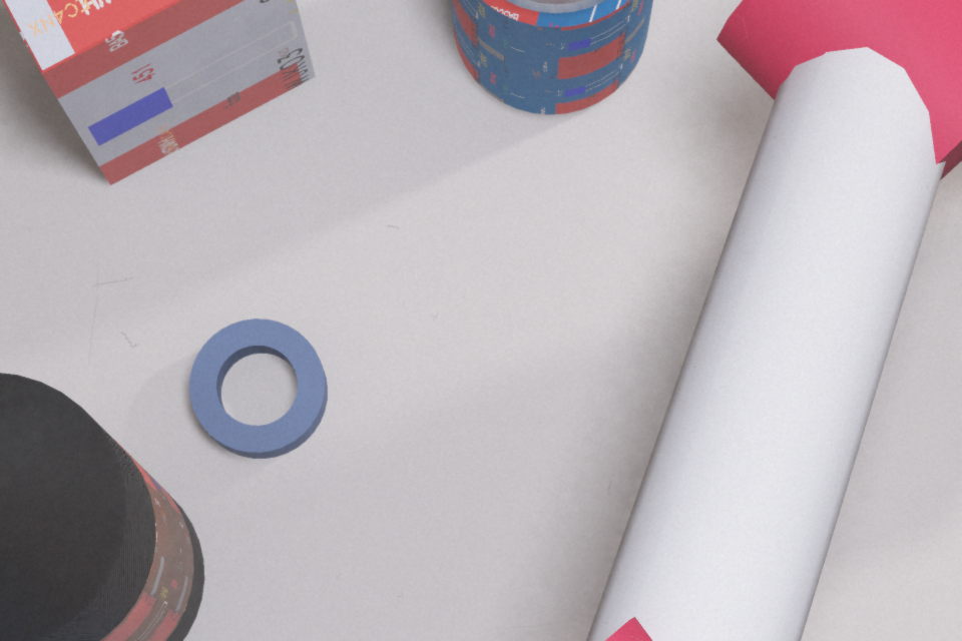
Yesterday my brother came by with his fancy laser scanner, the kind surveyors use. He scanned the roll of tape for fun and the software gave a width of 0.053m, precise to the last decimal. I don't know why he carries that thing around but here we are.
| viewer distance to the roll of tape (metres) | 1.1 |
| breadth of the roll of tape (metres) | 0.053 |
